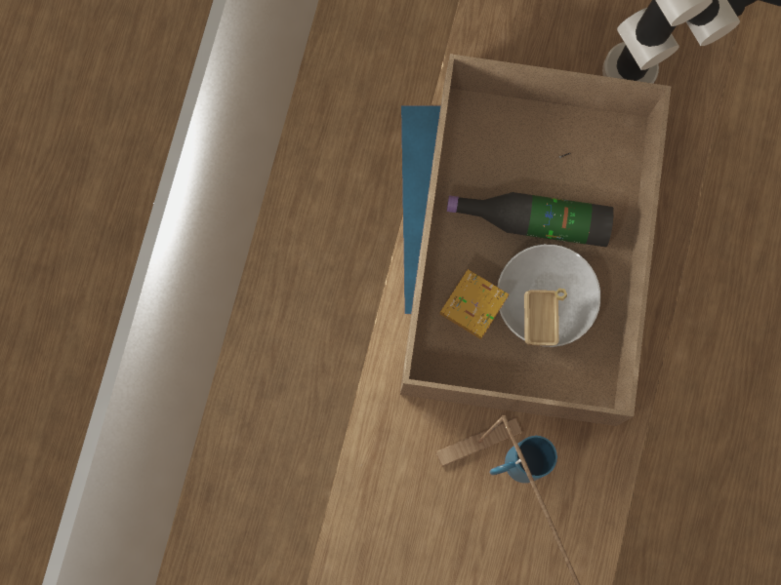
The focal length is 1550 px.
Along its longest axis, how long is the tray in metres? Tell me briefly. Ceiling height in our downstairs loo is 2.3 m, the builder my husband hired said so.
Around 0.1 m long.
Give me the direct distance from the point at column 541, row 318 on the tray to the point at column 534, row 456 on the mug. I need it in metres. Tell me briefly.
roughly 0.33 m
